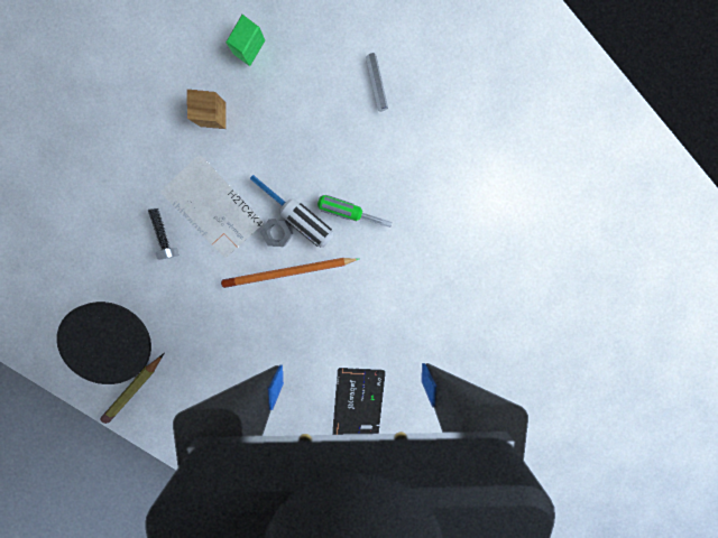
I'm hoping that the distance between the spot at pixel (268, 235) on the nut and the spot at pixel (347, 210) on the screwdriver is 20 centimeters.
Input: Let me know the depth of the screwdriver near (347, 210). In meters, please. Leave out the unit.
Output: 0.281
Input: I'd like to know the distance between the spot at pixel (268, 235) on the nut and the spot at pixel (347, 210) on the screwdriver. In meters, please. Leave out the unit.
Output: 0.08
